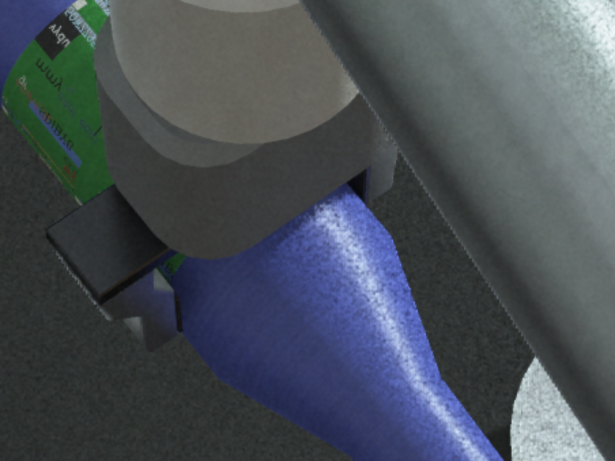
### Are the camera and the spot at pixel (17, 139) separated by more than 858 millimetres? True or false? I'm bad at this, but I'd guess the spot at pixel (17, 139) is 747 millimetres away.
True.

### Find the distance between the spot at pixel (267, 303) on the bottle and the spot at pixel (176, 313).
28 millimetres.

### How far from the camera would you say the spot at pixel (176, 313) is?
830 millimetres.

